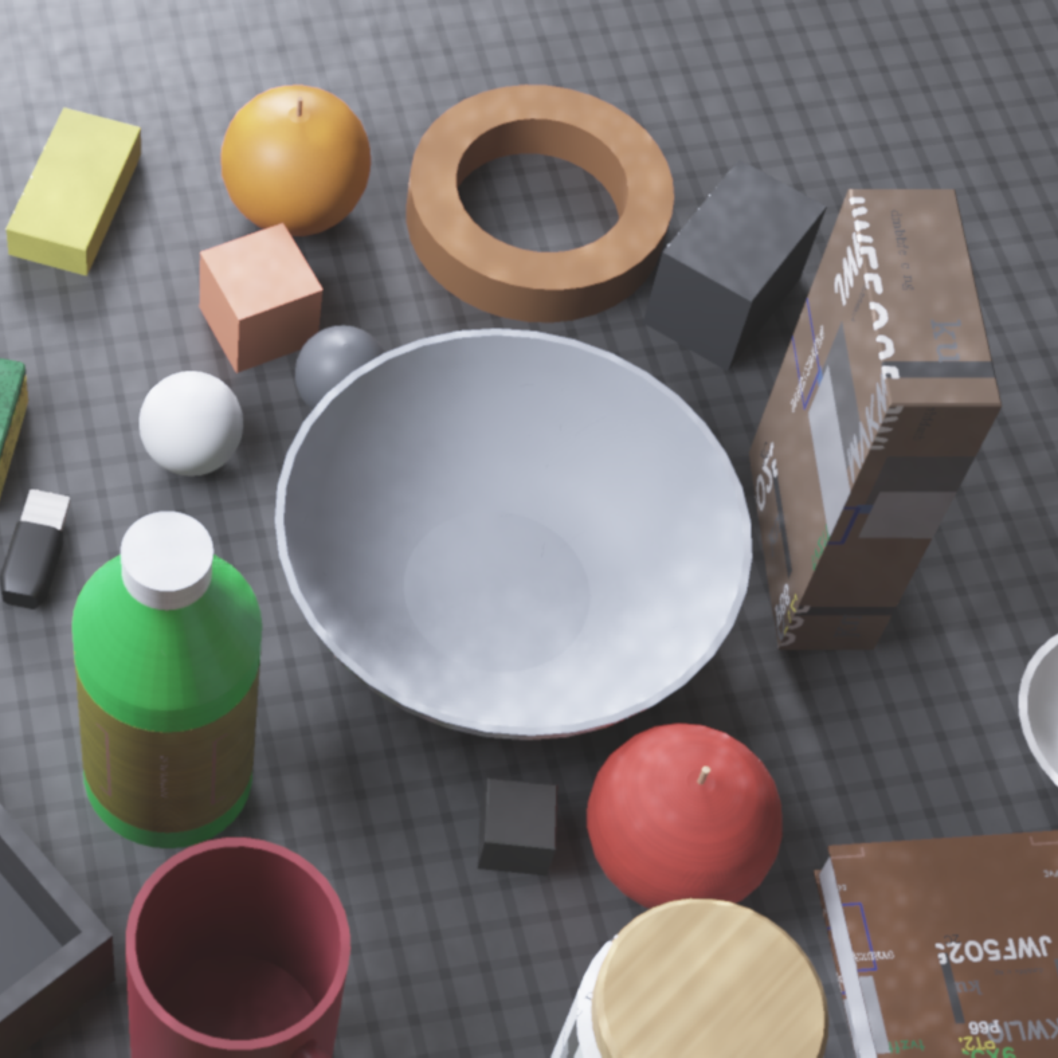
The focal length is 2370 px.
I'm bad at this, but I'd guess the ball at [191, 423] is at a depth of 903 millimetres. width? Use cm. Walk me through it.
Distance from the camera ≈ 96.4 cm
Edge pixels: (140, 423), (242, 423)
Size in pixels = 242 - 140 = 102 px
Actual size = distance from the camera × size in pixels / focal length = 96.4 × 102 / 2370 = 4.1 cm
